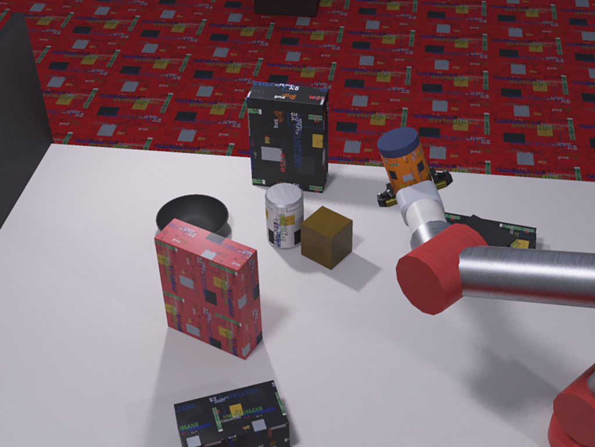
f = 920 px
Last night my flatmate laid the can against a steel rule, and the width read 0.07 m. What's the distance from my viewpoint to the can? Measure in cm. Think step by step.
True size ≈ 7.0 cm (your figure)
Endpoints: (265, 215), (303, 215)
Apparent size = 303 - 265 = 38 px
Depth = focal length * true size / apparent size = 920 * 7.0 / 38 = 169.5 cm
